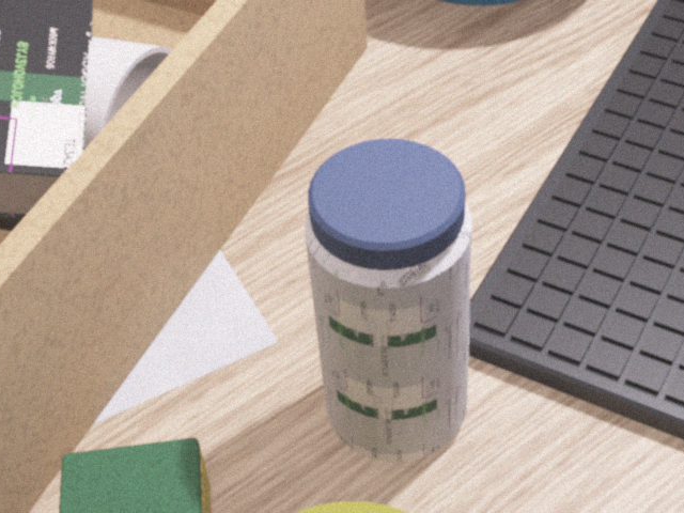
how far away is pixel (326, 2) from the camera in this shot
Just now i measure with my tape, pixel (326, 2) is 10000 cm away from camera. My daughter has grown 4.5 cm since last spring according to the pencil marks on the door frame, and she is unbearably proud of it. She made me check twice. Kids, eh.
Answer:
That 10000 cm doesn't fit this picture. I'd estimate 68 cm.
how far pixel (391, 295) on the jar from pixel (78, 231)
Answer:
14.3 cm
